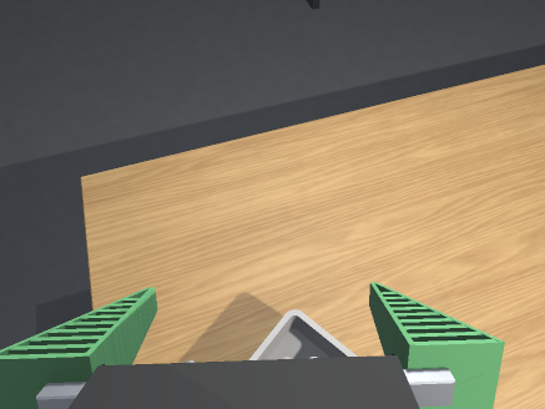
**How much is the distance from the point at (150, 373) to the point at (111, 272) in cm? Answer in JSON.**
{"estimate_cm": 44.6}

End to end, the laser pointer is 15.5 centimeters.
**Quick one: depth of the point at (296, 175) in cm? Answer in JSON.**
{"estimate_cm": 57.6}

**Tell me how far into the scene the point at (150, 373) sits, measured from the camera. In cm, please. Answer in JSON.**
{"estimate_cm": 9.8}

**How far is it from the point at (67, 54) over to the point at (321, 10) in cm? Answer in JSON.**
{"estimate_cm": 116.8}

